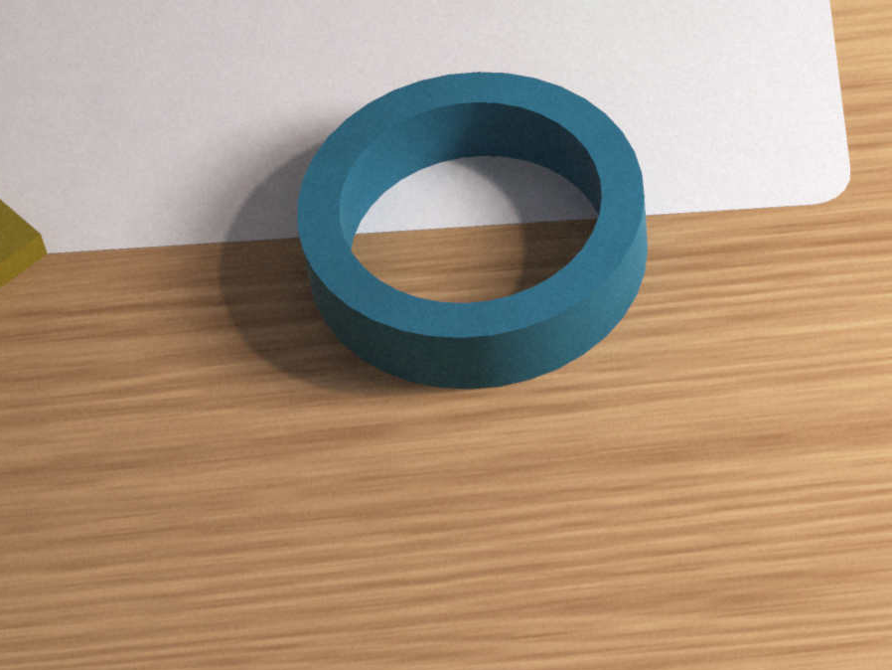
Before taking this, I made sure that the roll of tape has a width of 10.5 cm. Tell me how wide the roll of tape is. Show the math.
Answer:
Physical size ≈ 10.5 cm, as given
There's nothing to calculate: the width is 10.5 cm.
